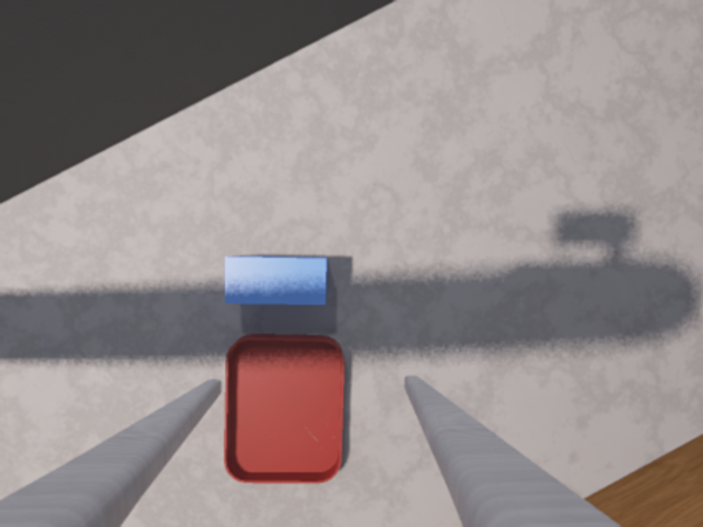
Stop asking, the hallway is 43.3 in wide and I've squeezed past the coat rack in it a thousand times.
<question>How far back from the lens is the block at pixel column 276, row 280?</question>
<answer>14.1 in.</answer>
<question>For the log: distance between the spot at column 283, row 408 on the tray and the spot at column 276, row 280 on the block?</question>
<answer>5.7 in.</answer>
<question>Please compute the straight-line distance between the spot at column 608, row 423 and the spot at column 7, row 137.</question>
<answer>66.2 in.</answer>
